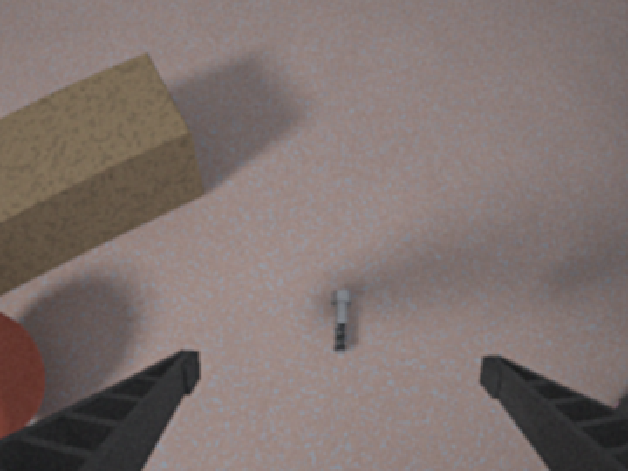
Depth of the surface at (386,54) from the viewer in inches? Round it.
12
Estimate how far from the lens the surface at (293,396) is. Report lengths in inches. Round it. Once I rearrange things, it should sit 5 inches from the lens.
7
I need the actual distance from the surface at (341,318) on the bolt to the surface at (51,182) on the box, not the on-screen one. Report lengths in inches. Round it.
5
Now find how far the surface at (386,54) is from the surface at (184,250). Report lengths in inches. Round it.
8
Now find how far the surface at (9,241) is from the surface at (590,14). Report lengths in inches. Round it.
20
